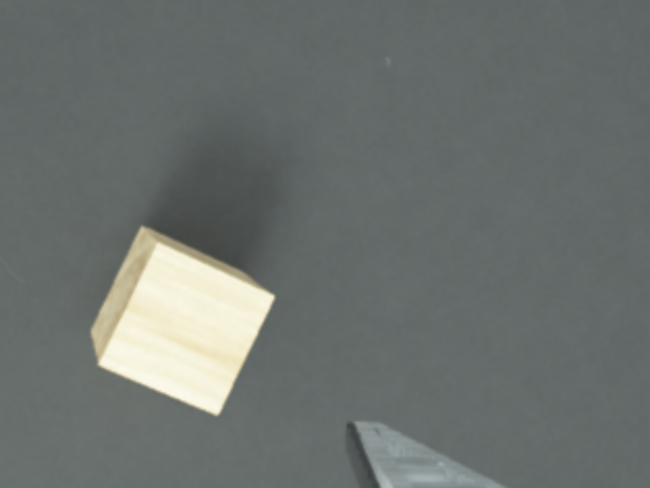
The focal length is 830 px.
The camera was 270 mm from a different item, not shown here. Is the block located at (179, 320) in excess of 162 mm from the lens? yes
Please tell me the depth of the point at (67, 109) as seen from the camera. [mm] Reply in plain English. The camera is separated from the point at (67, 109) by 252 mm.
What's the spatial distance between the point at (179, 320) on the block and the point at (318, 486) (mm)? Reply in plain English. As the crow flies, the point at (179, 320) on the block to the point at (318, 486) is 98 mm.
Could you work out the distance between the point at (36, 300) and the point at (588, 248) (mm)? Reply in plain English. As the crow flies, the point at (36, 300) to the point at (588, 248) is 200 mm.
